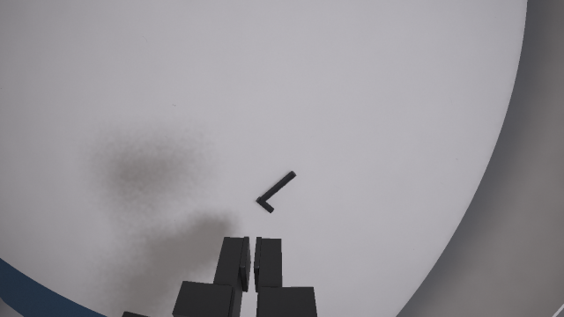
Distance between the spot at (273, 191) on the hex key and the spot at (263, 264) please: 73 mm.
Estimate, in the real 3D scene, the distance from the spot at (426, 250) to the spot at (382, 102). 145 mm.
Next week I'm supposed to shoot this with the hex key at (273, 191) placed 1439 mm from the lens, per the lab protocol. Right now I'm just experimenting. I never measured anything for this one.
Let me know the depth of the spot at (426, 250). 197 mm.
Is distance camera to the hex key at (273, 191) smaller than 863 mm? Yes.
